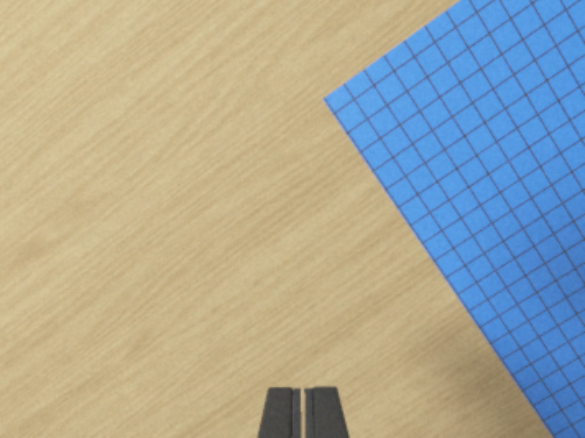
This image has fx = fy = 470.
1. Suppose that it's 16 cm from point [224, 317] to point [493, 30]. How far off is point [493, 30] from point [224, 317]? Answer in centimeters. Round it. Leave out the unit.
16
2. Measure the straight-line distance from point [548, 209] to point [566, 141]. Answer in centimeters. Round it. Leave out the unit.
3
